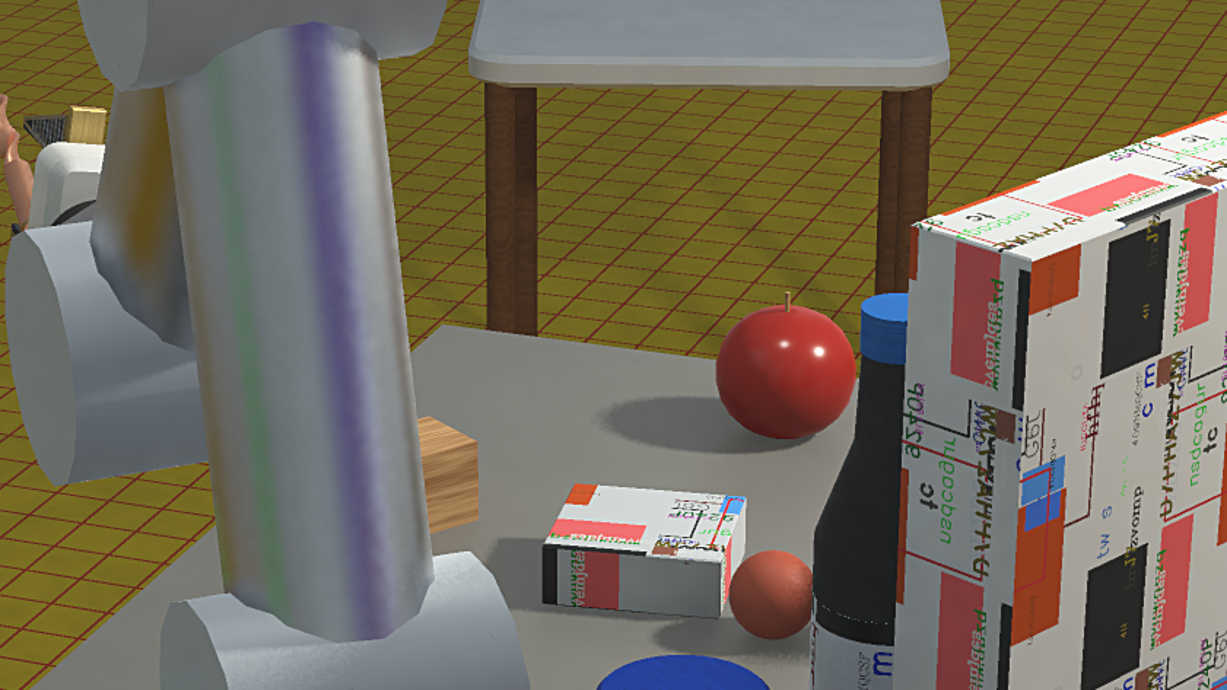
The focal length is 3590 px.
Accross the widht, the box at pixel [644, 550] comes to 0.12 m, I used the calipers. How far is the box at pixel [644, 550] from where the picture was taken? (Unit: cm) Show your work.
Actual span ~ 12.0 cm (your figure)
Opposite edges: (545, 543), (741, 558)
Apparent span = sqrt((741 - 545)**2 + (558 - 543)**2) = 197 px
Distance = focal length * actual span / apparent span = 3590 * 12.0 / 197 = 218.7 cm
